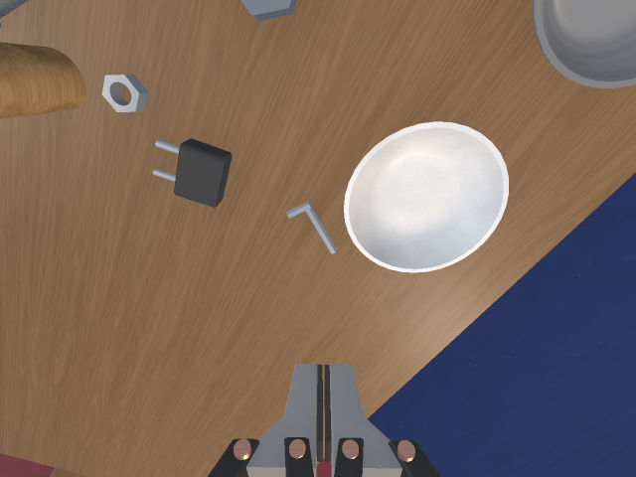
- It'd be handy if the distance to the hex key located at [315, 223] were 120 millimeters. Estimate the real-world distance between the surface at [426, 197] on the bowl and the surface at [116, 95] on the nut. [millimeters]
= 202
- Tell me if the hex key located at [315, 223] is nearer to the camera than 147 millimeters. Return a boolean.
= false
